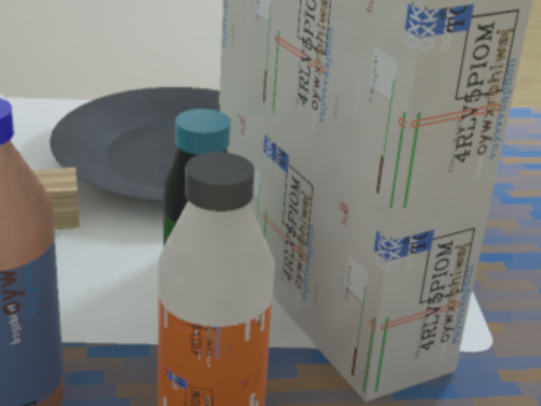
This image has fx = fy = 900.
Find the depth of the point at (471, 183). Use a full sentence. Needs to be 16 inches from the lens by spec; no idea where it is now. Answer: The z-distance from the camera to the point at (471, 183) is 18 inches.
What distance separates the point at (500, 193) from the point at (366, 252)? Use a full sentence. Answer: The straight-line distance between the point at (500, 193) and the point at (366, 252) is 11 inches.
